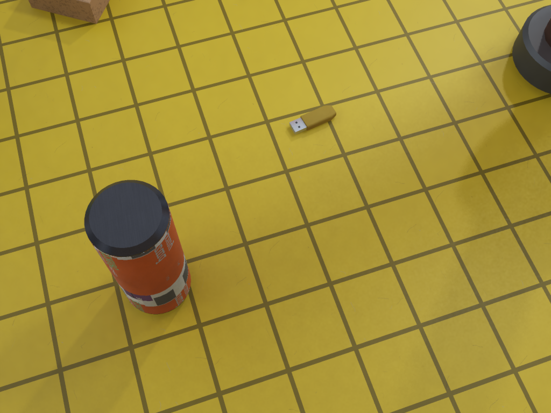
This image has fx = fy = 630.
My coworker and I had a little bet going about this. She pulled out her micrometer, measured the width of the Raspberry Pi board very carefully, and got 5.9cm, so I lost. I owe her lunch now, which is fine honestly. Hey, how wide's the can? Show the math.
Depth ≈ 40.3 cm
Edges: (108, 268), (174, 225)
Span in the image = √((174 - 108)² + (268 - 225)²) = 79 px
Physical span = depth · span in the image / focal length = 40.3 · 79 / 630 = 5.1 cm
